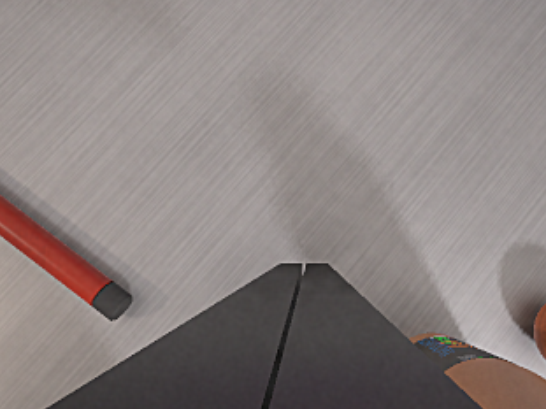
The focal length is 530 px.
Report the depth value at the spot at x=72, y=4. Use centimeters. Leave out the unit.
27.2
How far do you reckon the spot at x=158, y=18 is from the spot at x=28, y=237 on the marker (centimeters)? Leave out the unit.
11.9
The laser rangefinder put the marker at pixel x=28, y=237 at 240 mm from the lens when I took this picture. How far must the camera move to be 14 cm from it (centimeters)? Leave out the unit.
10
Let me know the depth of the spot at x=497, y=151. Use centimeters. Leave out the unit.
24.4
